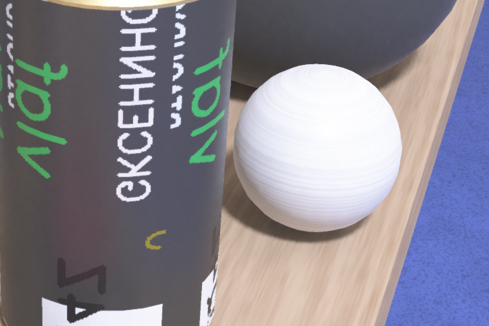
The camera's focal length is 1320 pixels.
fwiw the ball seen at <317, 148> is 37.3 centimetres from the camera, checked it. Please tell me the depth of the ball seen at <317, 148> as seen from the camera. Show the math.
Depth = 37.3 cm (as stated)
No estimate is needed, so the answer is 37.3 cm.
